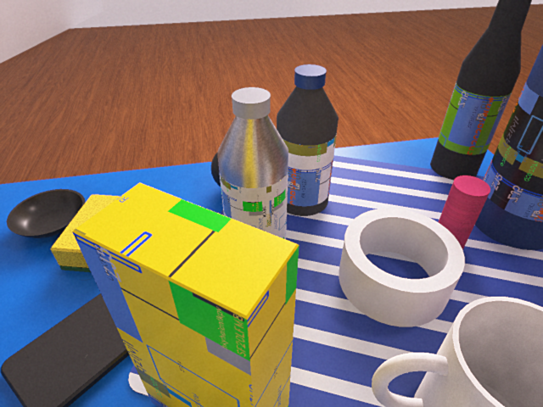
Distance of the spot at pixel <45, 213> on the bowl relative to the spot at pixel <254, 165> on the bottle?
286 mm
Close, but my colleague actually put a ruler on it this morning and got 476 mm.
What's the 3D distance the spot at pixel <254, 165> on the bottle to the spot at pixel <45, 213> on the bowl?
476 mm
